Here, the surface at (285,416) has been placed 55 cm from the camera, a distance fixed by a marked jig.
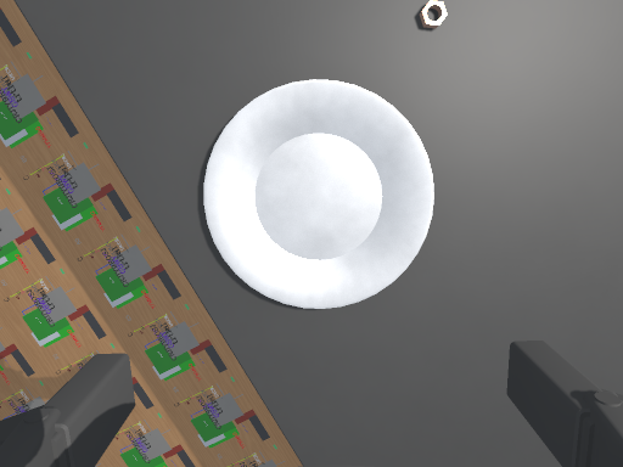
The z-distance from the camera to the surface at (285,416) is 55 cm.
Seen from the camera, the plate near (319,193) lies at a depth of 48.7 cm.
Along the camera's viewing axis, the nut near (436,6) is 44.4 cm out.
